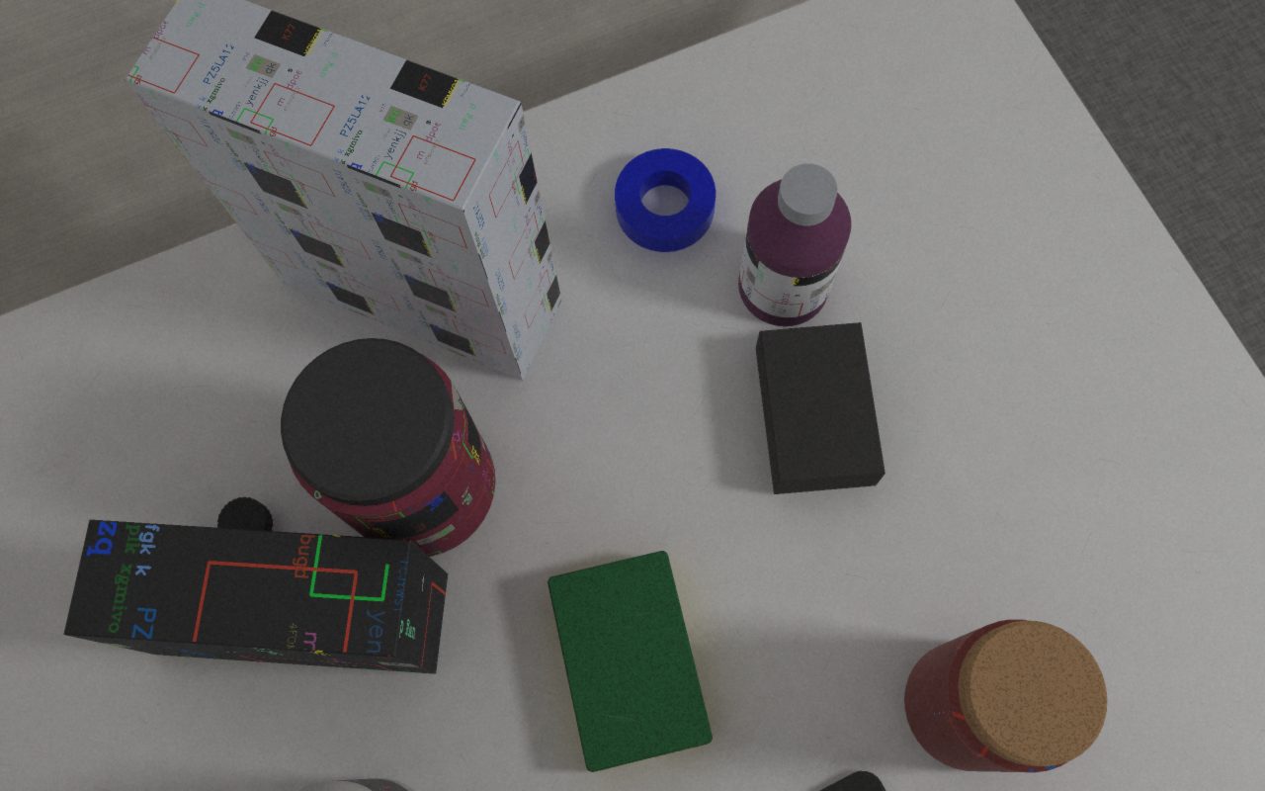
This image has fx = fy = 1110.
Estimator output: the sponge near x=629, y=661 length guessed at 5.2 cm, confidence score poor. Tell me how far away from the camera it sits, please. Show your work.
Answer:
Real size ≈ 10.6 cm
Endpoints: (604, 563), (650, 758)
Size in the image = √((650 - 604)² + (758 - 563)²) = 200 px
Distance = focal length · real size / size in the image = 1110 · 10.6 / 200 = 58.8 cm
